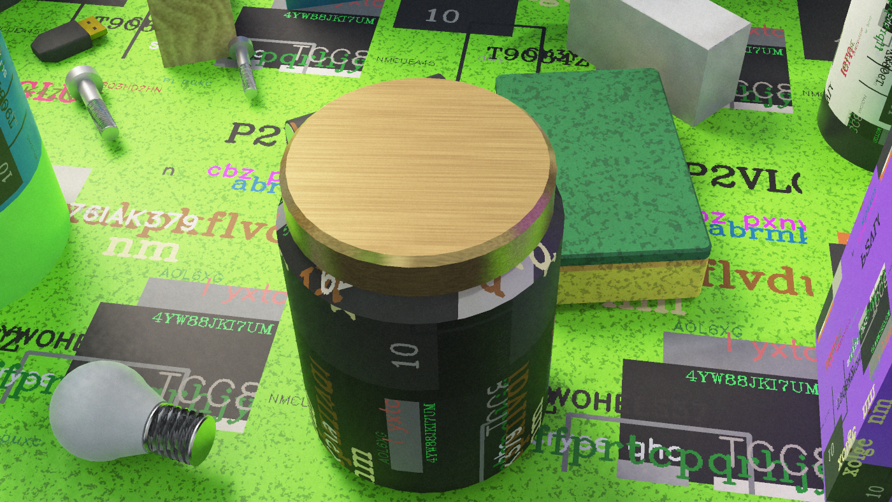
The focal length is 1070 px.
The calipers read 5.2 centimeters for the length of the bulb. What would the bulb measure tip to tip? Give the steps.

Real size ≈ 5.2 cm, as given
Answer: 5.2 cm
